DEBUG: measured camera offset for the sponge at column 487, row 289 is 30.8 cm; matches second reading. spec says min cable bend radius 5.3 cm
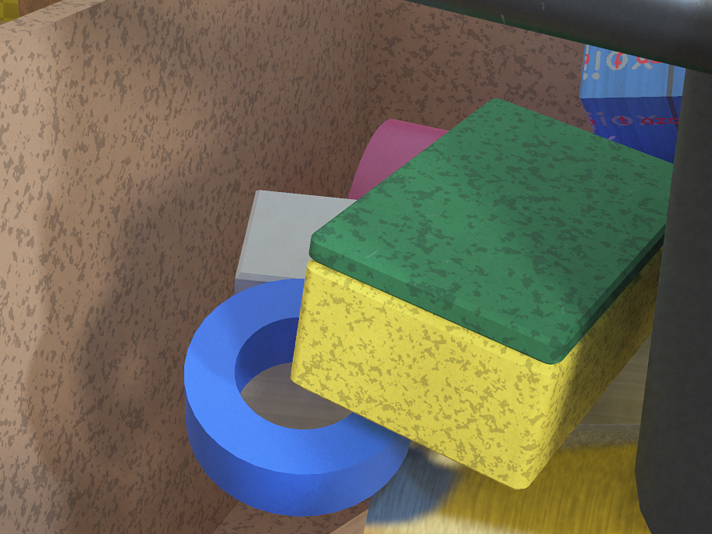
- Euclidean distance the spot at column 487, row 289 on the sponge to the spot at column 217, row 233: 22.5 cm
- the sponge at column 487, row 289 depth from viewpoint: 30.8 cm
